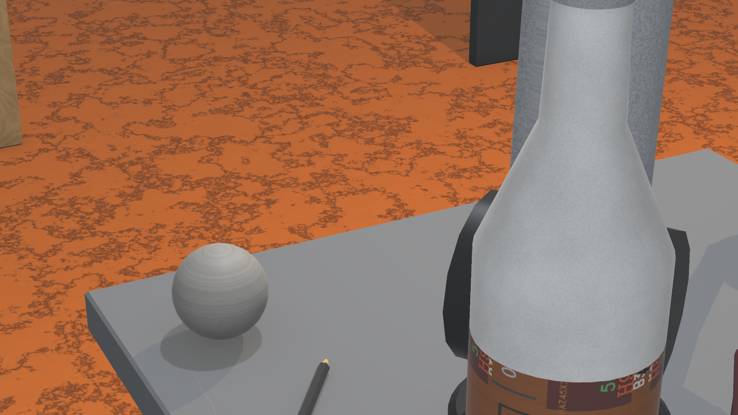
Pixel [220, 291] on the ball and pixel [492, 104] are 2.436 m apart.
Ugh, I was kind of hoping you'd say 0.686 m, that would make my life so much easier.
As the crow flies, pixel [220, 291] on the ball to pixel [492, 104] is 2.436 m.
